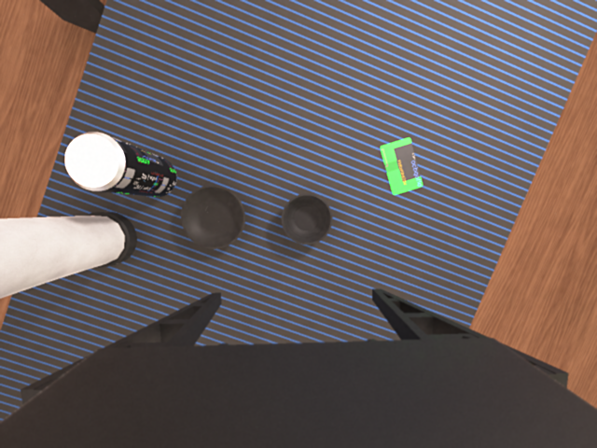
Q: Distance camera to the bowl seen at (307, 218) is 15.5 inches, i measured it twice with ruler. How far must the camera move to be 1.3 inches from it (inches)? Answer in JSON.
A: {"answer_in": 14.2}
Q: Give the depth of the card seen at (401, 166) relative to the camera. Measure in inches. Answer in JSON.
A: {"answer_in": 15.6}
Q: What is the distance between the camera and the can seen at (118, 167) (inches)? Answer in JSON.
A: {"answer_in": 10.2}
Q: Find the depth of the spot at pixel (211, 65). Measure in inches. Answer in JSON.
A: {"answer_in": 14.8}
